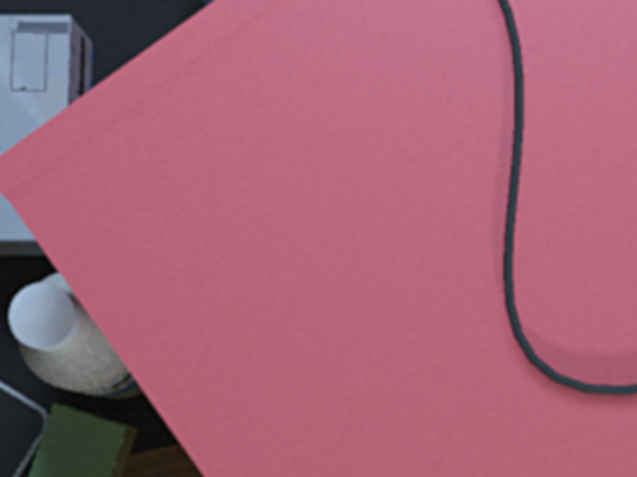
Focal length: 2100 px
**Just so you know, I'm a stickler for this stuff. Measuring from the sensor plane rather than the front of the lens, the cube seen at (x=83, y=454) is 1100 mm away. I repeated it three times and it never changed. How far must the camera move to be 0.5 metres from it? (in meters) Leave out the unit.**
0.6

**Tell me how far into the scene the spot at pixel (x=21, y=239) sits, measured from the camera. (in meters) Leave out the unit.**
1.082

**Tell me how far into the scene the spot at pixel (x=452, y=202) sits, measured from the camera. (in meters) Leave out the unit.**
0.733

